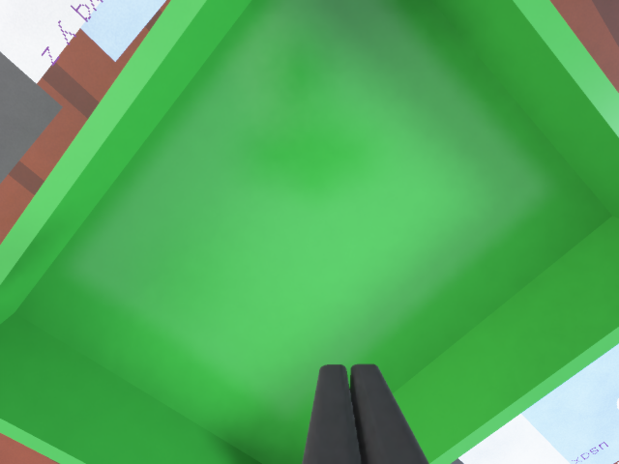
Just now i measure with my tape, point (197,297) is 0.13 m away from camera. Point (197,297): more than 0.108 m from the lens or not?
Yes
